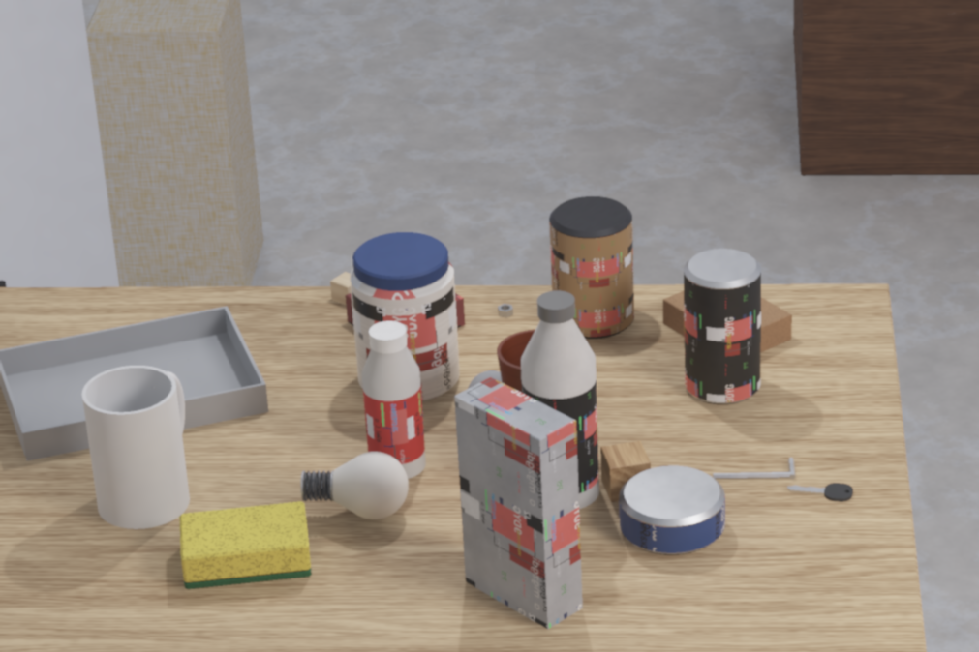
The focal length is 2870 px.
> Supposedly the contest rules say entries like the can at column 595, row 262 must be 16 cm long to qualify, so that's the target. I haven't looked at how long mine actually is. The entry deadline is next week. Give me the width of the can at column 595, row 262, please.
7 cm
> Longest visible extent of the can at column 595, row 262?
13 cm
